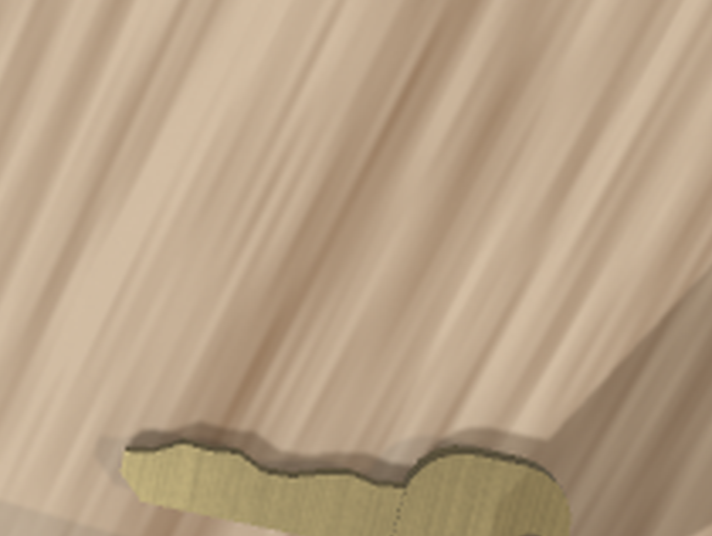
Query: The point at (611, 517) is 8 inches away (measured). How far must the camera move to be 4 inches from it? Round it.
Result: That would be 4 inches.
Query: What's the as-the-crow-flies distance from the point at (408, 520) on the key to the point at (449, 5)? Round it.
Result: Taking depth into account, the point at (408, 520) on the key and the point at (449, 5) are 3 inches apart.
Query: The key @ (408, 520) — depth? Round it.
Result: Along the camera's viewing axis, the key @ (408, 520) is 8 inches out.
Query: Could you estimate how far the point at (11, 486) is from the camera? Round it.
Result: The z-distance from the camera to the point at (11, 486) is 8 inches.
